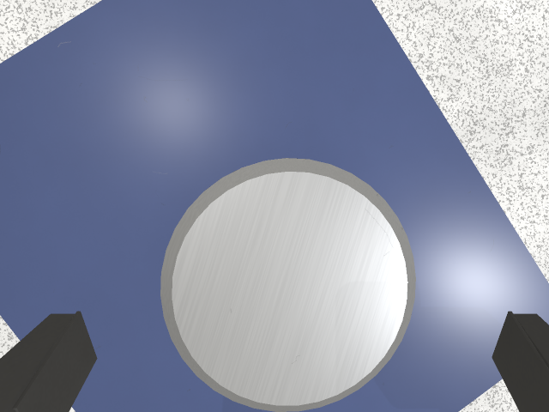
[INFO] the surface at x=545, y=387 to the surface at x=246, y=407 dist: 18 centimetres
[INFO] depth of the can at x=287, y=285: 11 centimetres
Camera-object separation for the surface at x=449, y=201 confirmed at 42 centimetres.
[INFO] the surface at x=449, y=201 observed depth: 42 centimetres
